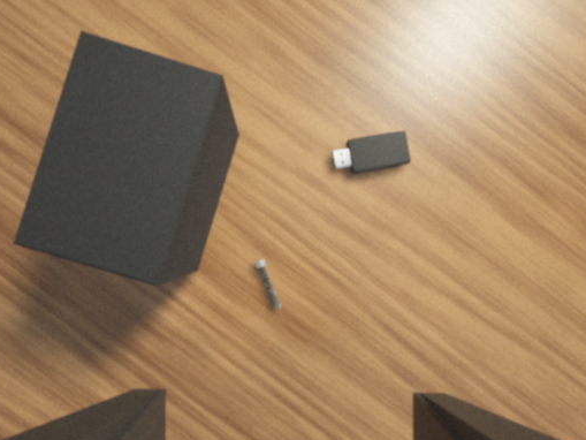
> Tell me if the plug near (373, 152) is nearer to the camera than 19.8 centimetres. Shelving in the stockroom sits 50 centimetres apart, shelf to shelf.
yep
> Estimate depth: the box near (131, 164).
around 9.2 centimetres
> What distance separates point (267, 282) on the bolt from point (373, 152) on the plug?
around 7.1 centimetres
